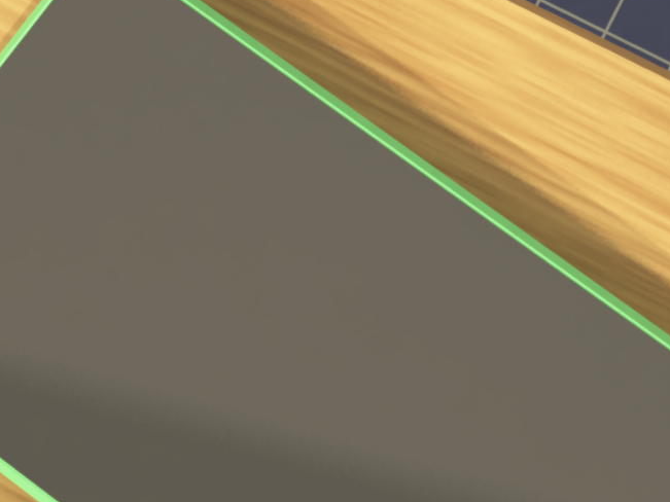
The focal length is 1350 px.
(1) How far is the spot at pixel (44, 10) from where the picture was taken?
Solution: 8.4 in
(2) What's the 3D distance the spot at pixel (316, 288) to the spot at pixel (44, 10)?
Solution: 2.4 in
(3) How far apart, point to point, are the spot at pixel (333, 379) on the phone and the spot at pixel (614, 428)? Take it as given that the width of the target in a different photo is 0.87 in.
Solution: 1.7 in
